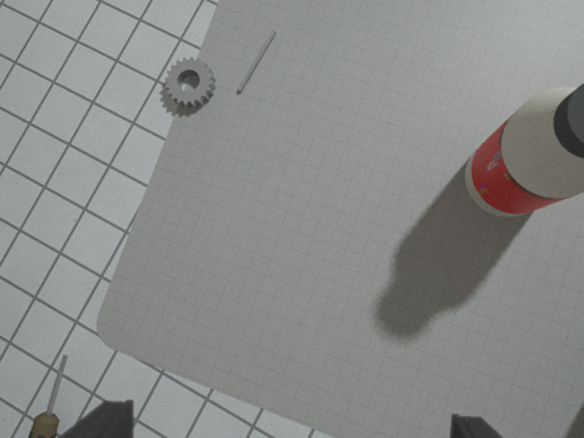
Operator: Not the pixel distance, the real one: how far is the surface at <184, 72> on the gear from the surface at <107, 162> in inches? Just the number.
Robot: 3.1
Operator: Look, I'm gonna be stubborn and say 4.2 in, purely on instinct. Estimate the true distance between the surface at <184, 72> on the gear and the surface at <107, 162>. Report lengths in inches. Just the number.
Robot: 3.1
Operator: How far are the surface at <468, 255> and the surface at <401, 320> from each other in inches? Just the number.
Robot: 2.2
